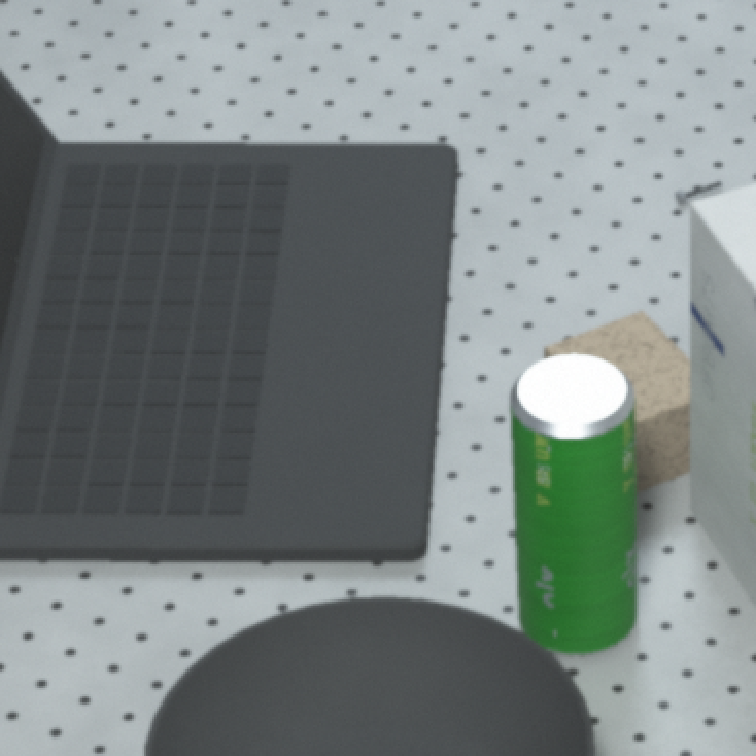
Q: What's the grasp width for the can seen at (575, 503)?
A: Roughly 5 cm.
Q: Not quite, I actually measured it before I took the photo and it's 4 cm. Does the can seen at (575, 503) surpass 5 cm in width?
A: No.
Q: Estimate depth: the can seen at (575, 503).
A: It's 137 cm away.
